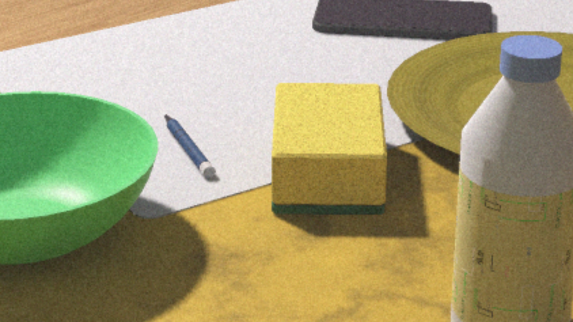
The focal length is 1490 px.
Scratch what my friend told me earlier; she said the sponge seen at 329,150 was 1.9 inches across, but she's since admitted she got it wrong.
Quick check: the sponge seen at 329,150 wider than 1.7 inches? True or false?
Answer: True.
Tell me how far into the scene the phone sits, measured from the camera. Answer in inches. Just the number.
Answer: 46.7
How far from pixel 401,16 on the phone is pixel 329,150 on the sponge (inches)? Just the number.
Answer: 12.1
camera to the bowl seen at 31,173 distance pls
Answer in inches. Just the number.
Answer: 36.5
